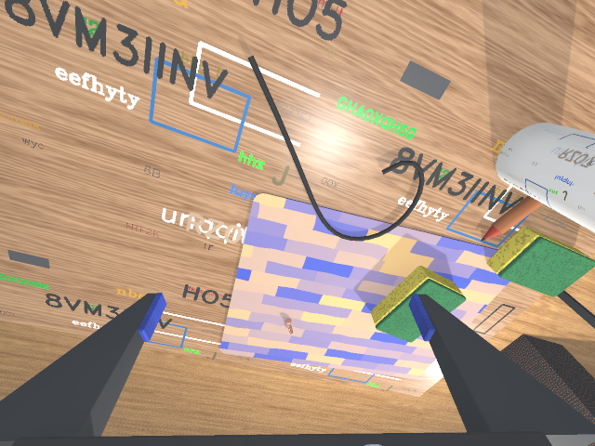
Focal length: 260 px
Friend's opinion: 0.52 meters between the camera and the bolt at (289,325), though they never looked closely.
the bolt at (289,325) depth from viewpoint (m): 0.405
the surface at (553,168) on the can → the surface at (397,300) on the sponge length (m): 0.222
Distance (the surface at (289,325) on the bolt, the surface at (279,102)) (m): 0.313
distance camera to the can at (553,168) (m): 0.221
